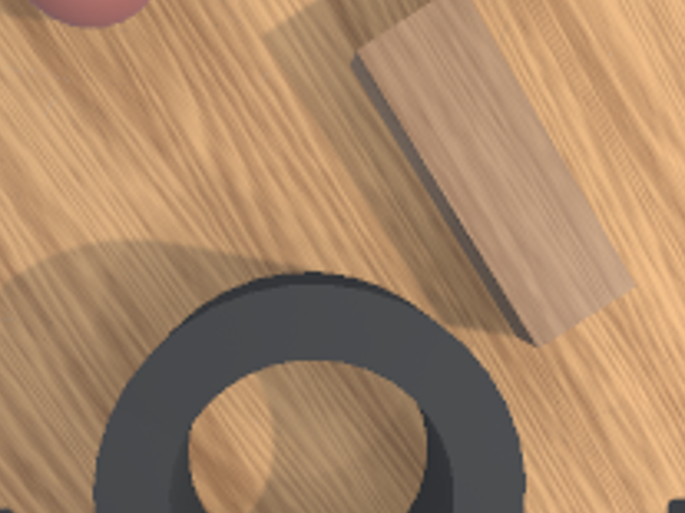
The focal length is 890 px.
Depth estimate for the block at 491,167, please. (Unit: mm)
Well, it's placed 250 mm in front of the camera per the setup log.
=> 250 mm
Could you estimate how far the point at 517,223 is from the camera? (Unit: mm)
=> 251 mm
